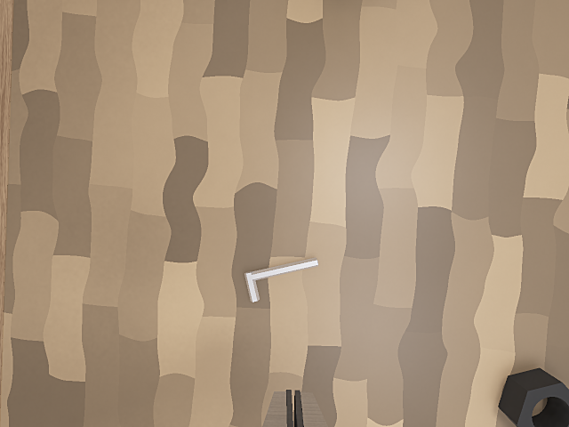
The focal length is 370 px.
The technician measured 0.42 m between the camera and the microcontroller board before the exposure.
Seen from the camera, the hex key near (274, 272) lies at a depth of 0.24 m.
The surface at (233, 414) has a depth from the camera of 0.25 m.
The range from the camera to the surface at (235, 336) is 0.25 m.
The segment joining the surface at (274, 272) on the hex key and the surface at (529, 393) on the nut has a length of 0.17 m.
